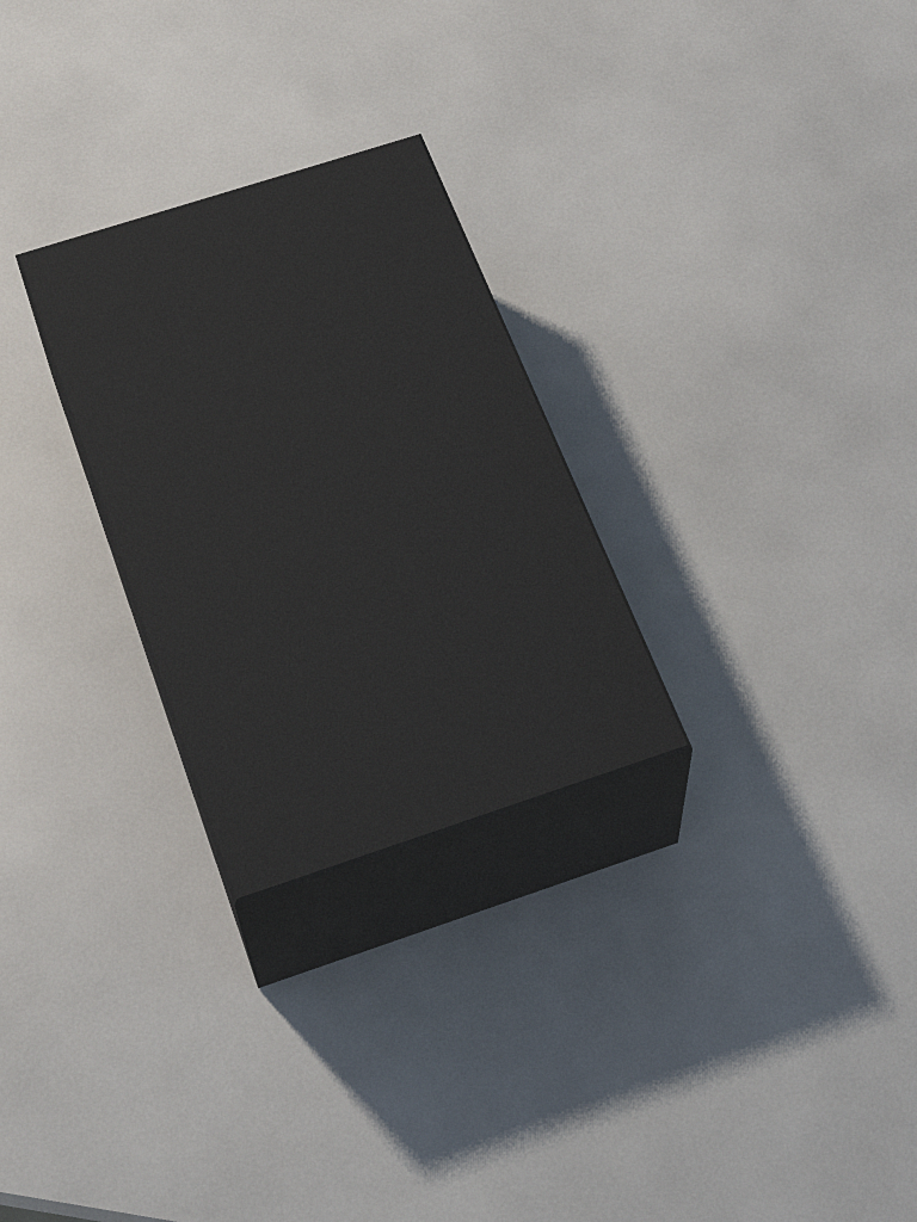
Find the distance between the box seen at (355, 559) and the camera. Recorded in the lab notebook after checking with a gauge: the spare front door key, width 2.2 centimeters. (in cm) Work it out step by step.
True size ~ 9.1 cm
Opposite edges: (135, 622), (571, 475)
Apparent size = sqrt((571 - 135)**2 + (622 - 475)**2) = 460 px
Focal length ~ 2490 px
Depth = focal length * true size / apparent size = 2490 * 9.1 / 460 = 49.3 cm
